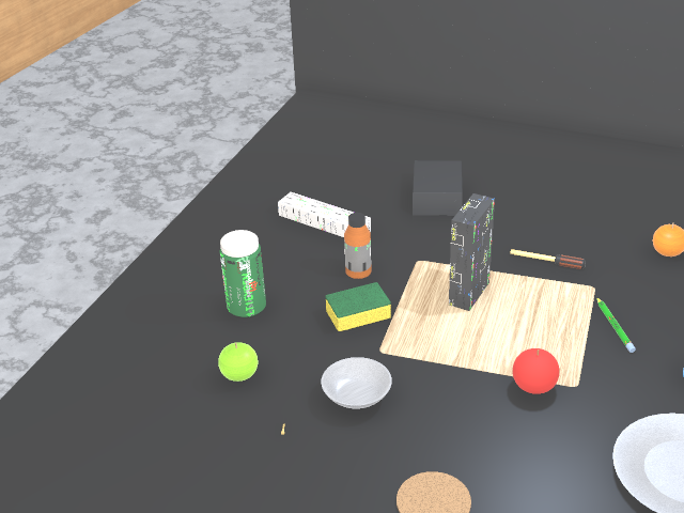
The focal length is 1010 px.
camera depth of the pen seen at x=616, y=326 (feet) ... 6
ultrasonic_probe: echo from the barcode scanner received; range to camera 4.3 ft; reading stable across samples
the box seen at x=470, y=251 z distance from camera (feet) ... 5
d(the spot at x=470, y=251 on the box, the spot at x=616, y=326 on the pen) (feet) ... 1
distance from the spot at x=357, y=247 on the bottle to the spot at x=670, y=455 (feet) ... 2
